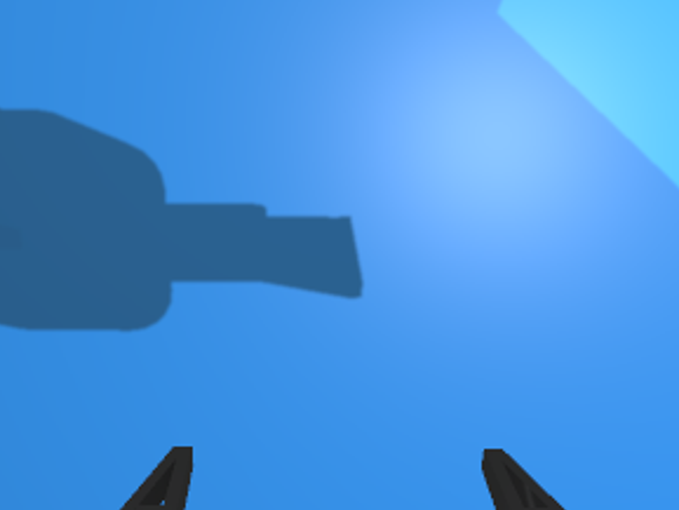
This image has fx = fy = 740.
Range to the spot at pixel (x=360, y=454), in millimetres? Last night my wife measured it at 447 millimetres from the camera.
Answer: 447 millimetres from the camera.
